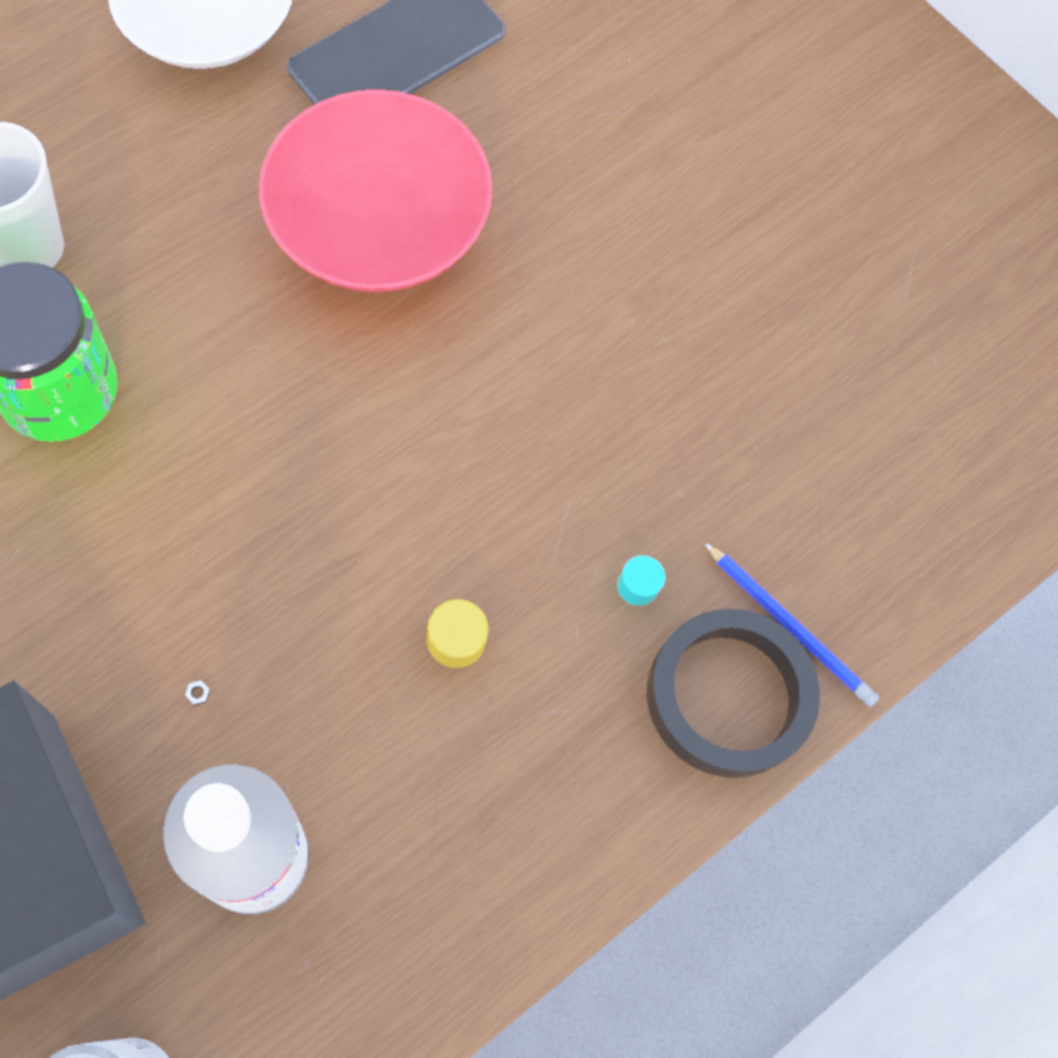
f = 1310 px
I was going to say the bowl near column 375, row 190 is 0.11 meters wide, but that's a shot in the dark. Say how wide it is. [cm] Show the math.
Depth: about 90.8 cm
Opposite edges: (299, 265), (451, 113)
Apparent size = sqrt((451 - 299)^2 + (265 - 113)^2) = 215 px
True size = depth * apparent size / focal length = 90.8 * 215 / 1310 = 14.9 cm
